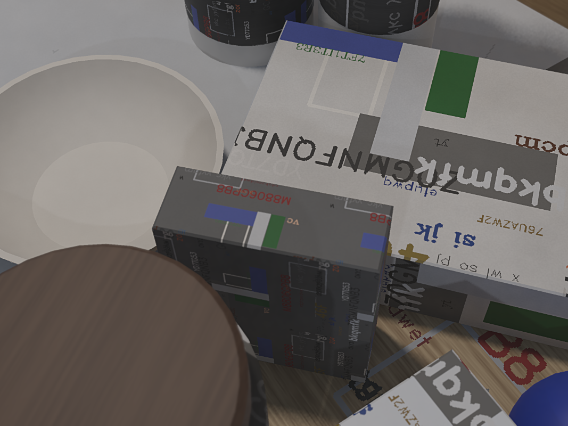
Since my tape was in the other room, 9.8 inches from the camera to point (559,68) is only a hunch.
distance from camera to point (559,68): 17.2 inches
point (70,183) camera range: 15.6 inches
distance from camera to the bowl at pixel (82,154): 16 inches
